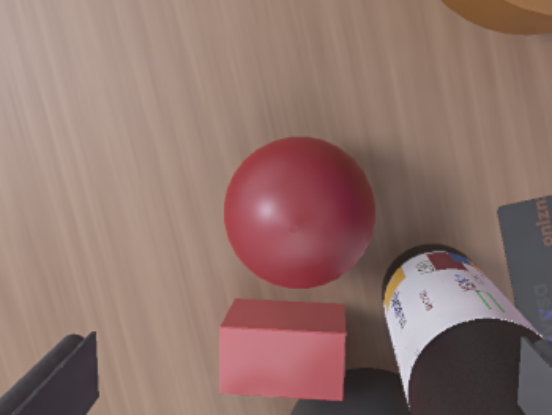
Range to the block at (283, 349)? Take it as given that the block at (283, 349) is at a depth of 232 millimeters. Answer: 232 millimeters
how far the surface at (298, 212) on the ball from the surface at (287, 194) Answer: 8 millimeters
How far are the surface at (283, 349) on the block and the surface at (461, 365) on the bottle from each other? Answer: 101 millimeters
